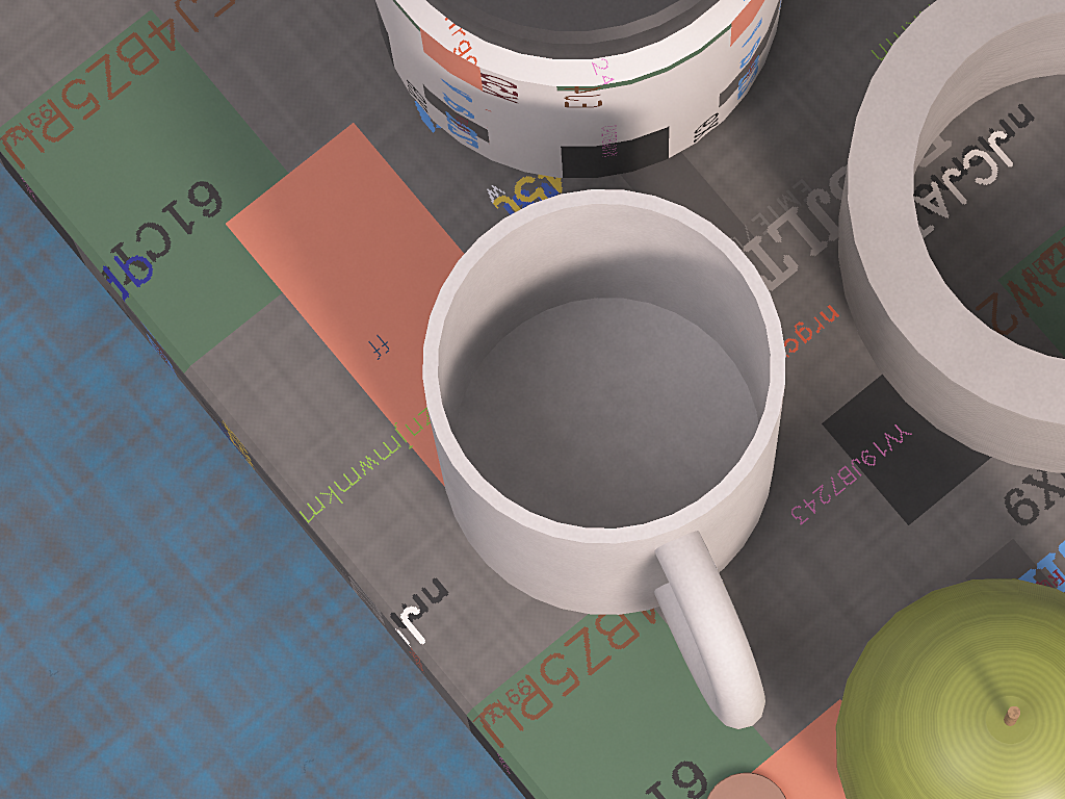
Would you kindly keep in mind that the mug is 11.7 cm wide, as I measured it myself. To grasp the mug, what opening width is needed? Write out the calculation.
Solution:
Physical span: about 11.7 cm (your figure)
So the width is 11.7 cm.
